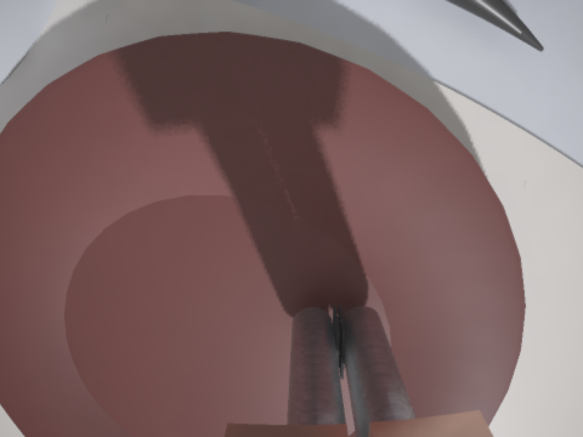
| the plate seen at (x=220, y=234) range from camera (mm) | 122 |
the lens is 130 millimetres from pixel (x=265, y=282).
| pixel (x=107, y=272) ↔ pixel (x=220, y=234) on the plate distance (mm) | 45 |
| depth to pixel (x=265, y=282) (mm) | 130 |
